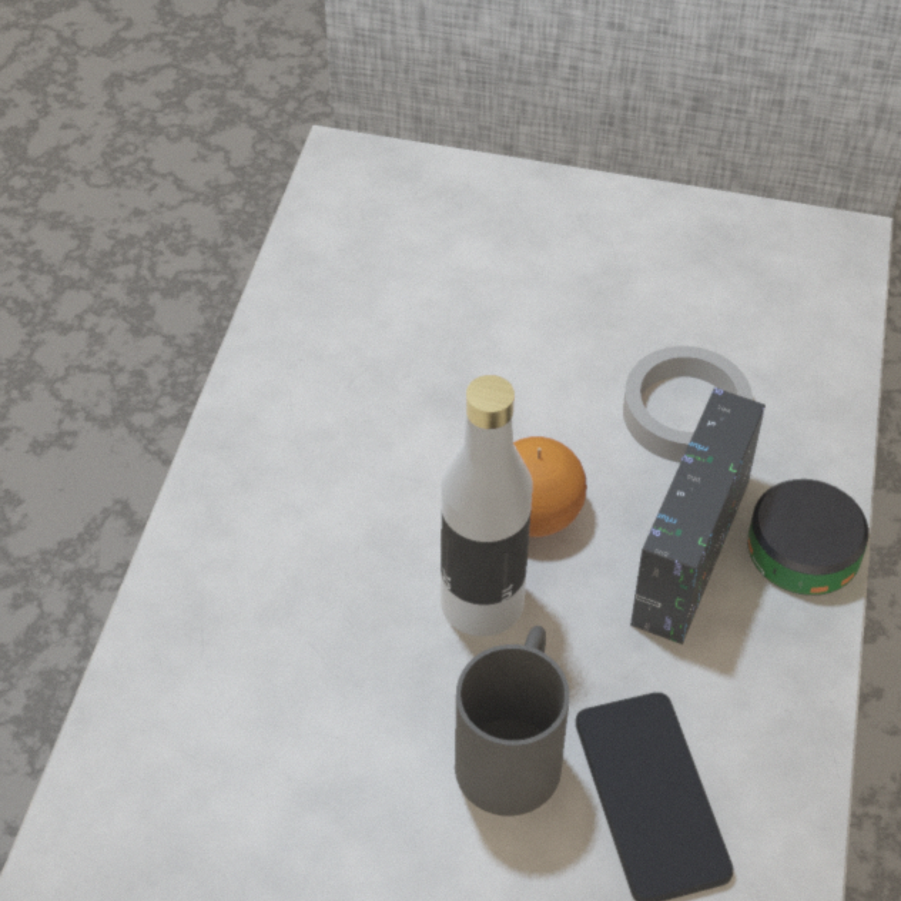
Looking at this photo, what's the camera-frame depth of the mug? 46.8 in
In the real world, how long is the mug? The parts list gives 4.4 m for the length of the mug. About 4.4 in, going by the photo. Is 4.4 m a typo?
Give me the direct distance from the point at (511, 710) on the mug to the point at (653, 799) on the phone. 4.4 in
